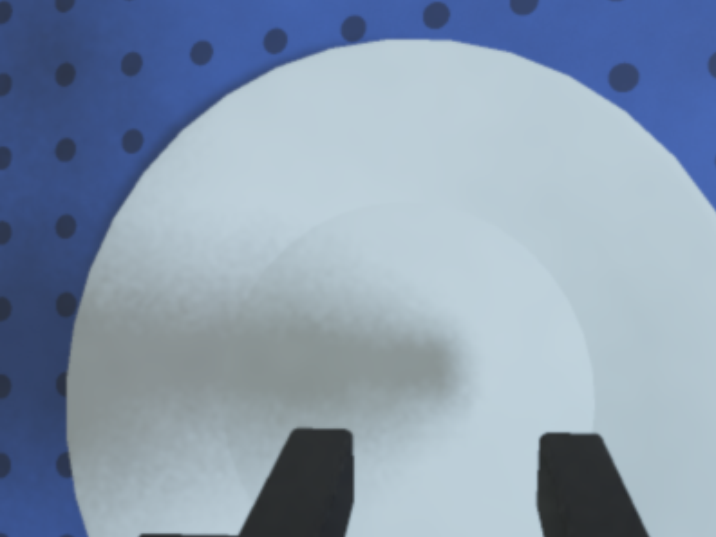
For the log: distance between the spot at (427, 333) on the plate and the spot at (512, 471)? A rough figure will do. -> around 5 centimeters
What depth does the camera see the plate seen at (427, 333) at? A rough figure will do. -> around 23 centimeters
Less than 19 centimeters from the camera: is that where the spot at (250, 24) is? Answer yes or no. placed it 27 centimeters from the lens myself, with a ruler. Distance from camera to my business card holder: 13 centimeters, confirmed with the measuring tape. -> no
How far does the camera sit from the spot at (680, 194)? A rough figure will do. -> around 19 centimeters
